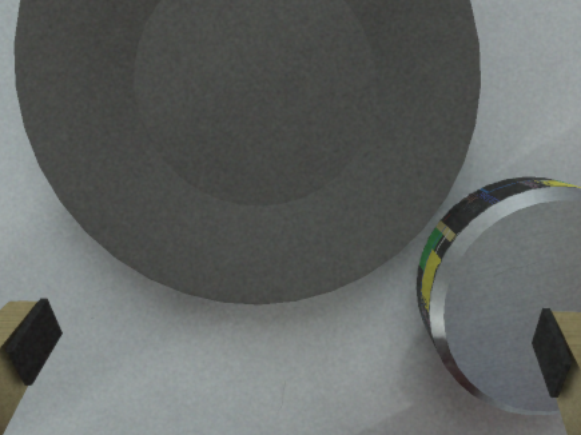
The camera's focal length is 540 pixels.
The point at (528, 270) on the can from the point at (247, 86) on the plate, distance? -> 4.7in
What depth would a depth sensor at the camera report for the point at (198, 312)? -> 8.7in
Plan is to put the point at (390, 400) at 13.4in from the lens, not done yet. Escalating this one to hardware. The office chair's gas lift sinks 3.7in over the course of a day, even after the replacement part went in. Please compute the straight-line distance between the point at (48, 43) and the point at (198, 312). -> 4.4in
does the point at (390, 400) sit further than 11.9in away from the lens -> no
